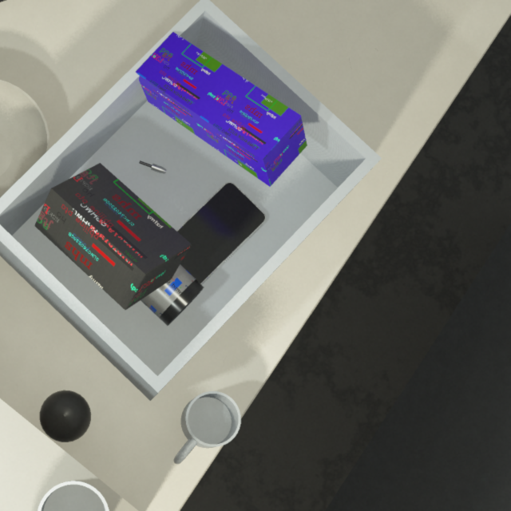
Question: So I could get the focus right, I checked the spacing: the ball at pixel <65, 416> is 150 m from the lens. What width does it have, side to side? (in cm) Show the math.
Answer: 150 m can't be right, so I'll go by the picture.
Depth ≈ 159.1 cm
Edges: (39, 416), (90, 416)
Size in the image = 90 - 39 = 51 px
Focal length ≈ 1250 px
Physical size = depth × size in the image / focal length = 159.1 × 51 / 1250 = 6.5 cm
